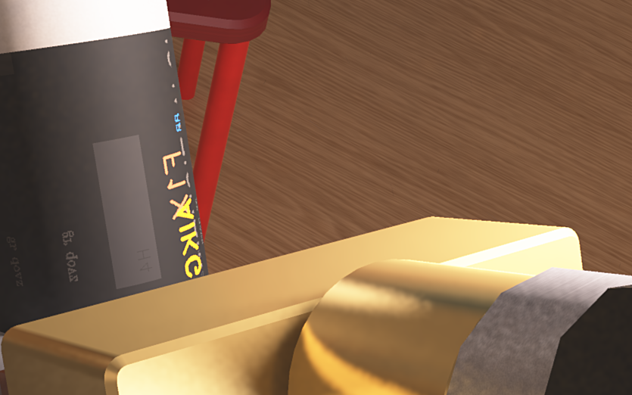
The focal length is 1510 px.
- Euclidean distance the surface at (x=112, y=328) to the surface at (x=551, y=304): 4 inches
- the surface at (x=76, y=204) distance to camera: 15 inches
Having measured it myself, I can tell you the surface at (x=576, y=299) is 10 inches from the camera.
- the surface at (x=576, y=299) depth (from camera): 10 inches
